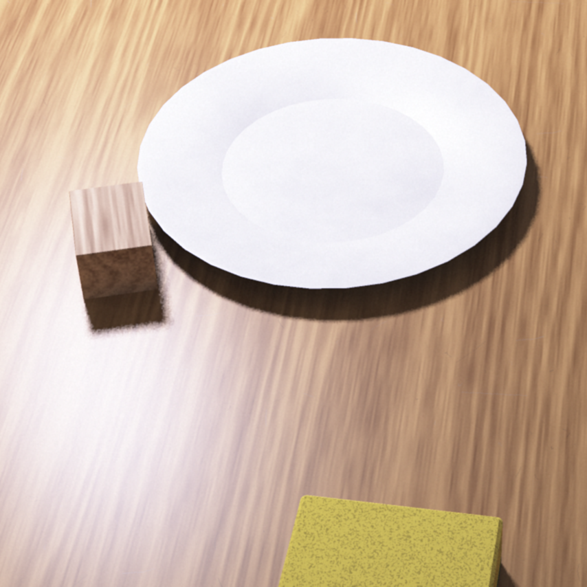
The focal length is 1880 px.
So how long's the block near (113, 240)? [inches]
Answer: Somewhere around 2.7 inches.
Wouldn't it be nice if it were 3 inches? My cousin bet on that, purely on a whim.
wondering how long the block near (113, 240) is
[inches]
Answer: Around 2.7 inches long.
